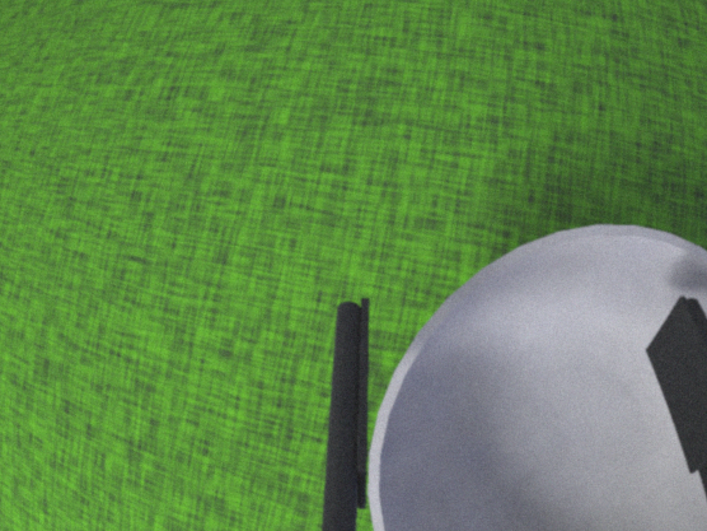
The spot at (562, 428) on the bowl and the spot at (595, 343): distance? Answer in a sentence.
In the real scene, the spot at (562, 428) on the bowl and the spot at (595, 343) are separated by 3.3 cm, point to point.
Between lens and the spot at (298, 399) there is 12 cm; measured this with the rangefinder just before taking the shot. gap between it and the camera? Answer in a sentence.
The camera sees the spot at (298, 399) at a depth of 12 cm.
